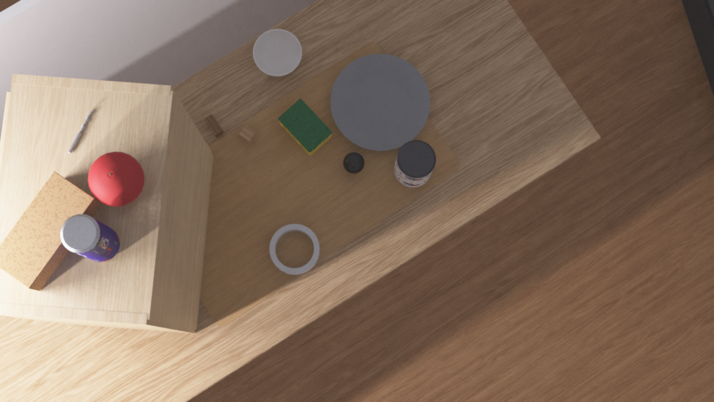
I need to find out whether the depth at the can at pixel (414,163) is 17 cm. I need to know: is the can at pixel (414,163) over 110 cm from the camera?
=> yes
